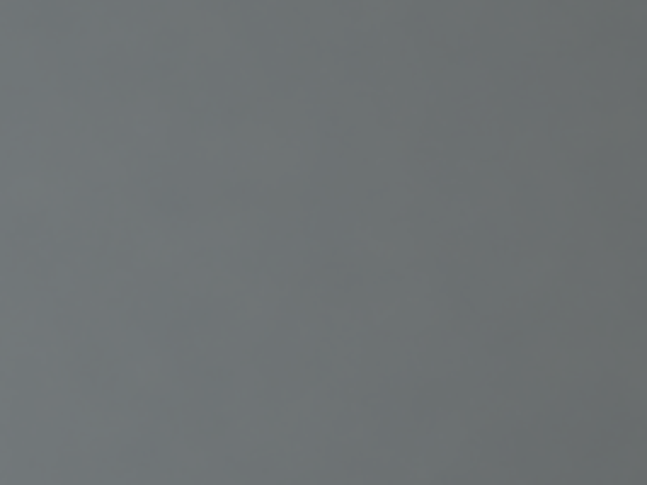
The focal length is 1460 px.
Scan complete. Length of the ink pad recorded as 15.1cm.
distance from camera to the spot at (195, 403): 24.2cm.
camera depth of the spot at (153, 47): 22.1cm.
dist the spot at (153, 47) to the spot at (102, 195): 2.5cm.
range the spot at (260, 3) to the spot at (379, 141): 2.8cm.
